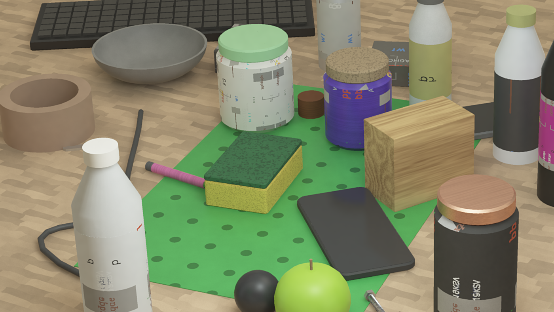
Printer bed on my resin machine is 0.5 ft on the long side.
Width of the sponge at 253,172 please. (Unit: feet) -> roughly 0.3 ft
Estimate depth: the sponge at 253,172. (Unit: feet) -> roughly 5 ft
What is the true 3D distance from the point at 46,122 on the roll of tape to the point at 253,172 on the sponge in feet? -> roughly 0.9 ft
